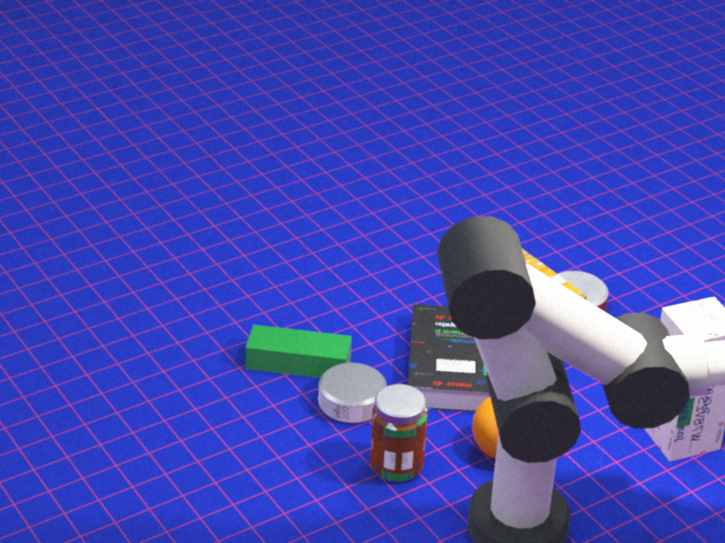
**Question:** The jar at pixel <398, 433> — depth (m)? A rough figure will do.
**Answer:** About 1.9 m

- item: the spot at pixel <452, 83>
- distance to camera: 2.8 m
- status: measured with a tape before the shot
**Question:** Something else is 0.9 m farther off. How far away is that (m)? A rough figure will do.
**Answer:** 3.7 m

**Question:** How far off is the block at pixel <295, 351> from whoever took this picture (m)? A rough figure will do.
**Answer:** About 2.1 m

